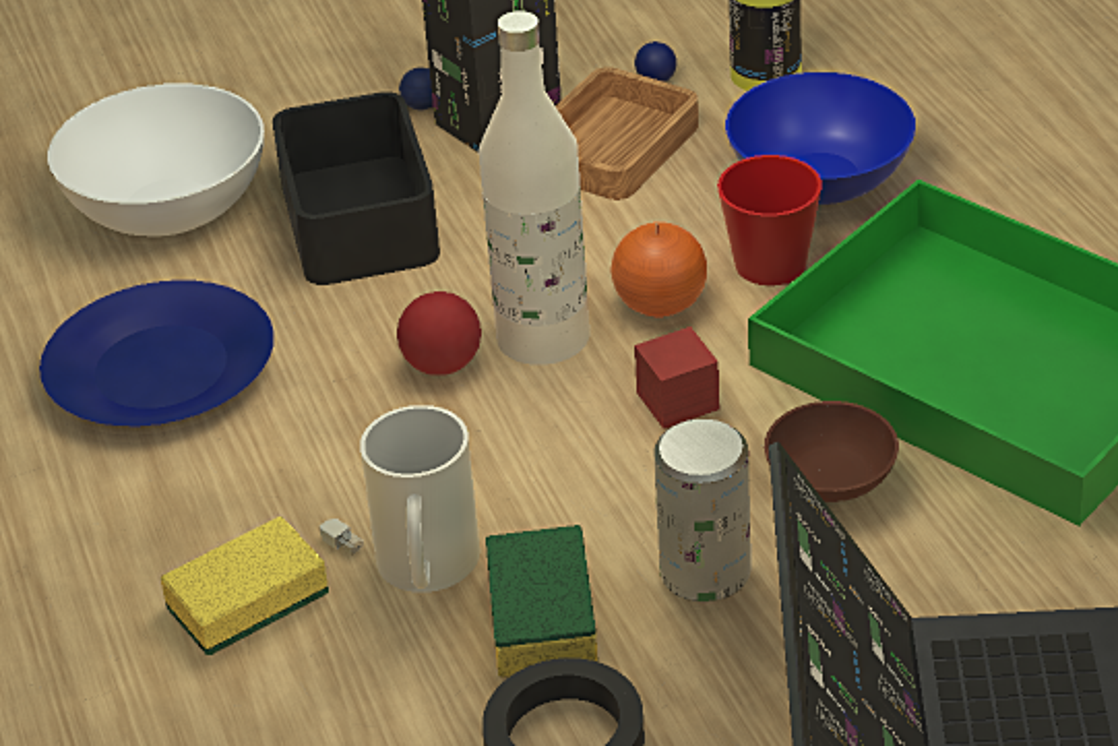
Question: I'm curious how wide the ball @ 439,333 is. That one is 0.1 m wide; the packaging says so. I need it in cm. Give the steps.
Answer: Actual size: about 10.0 cm (from the question)
So the width is 10.0 cm.
